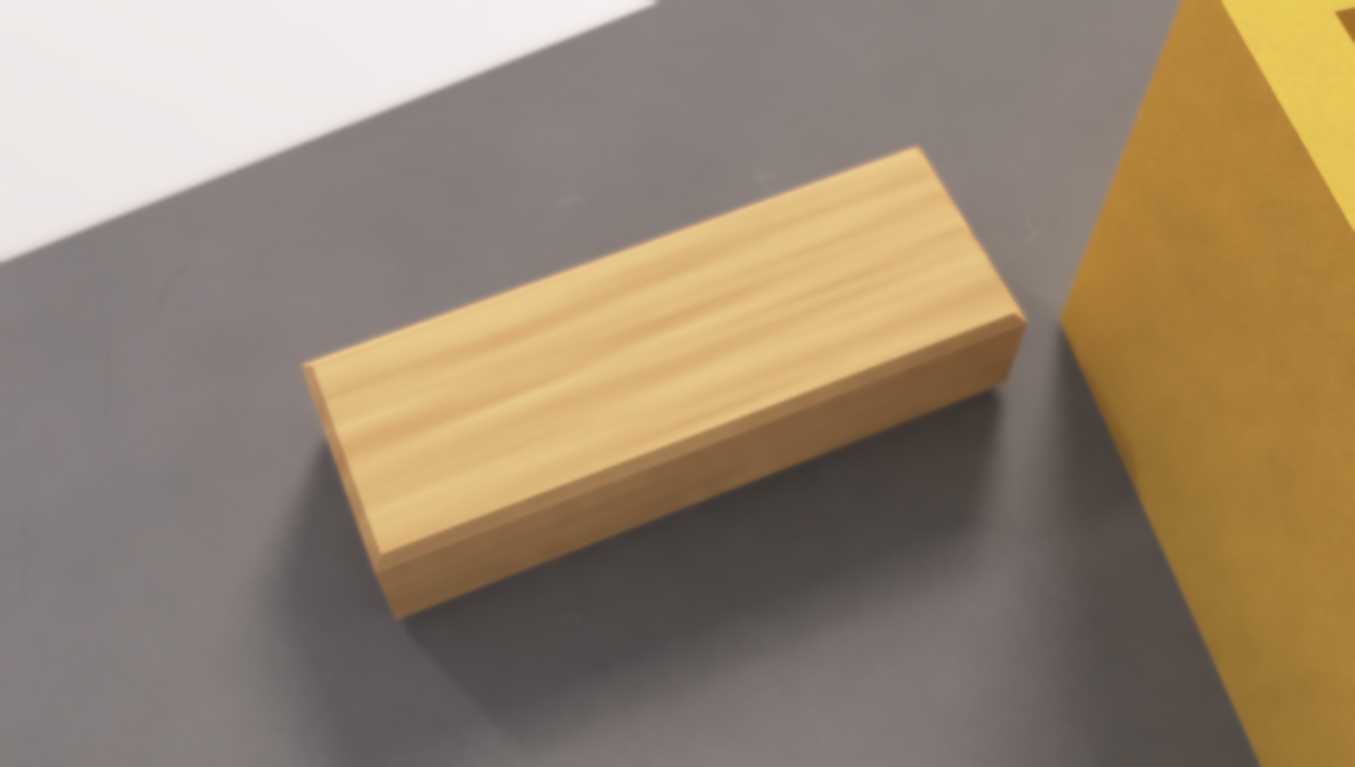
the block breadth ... 1.4 inches
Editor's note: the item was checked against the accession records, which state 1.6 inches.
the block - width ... 1.6 inches
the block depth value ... 9.6 inches
